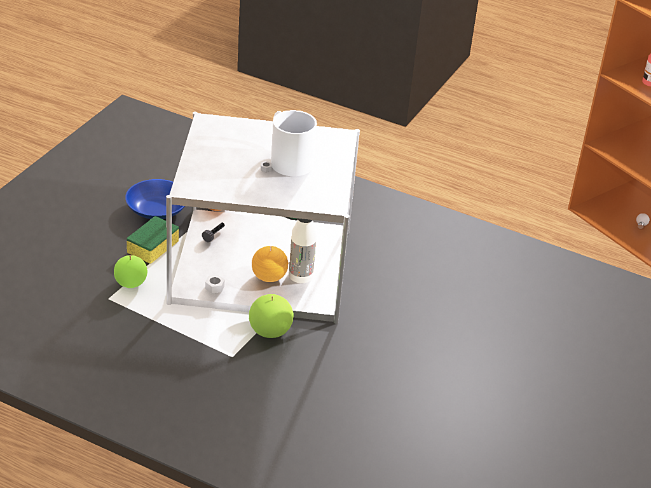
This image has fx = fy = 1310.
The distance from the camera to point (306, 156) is 7.7 feet.
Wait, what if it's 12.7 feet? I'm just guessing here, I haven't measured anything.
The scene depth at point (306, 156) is 7.7 feet.
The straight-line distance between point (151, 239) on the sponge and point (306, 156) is 1.2 feet.
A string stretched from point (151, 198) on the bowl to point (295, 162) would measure 1.5 feet.
